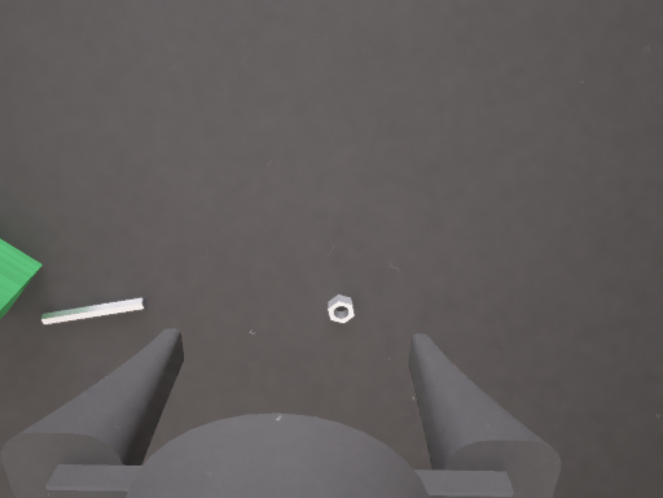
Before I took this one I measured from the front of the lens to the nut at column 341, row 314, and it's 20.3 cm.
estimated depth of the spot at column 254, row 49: 15.4 cm
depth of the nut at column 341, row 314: 20.3 cm
